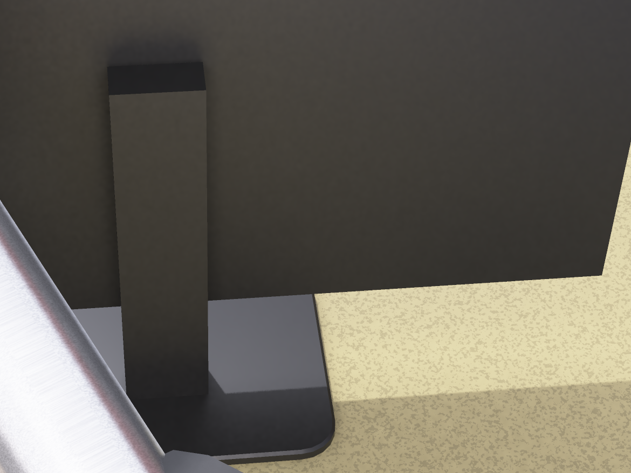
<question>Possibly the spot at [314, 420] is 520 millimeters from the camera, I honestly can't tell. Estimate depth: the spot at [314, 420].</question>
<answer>It's about 1208 millimeters away.</answer>
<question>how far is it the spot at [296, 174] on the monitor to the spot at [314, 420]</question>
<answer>About 183 millimeters.</answer>
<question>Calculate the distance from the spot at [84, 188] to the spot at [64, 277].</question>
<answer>Roughly 80 millimeters.</answer>
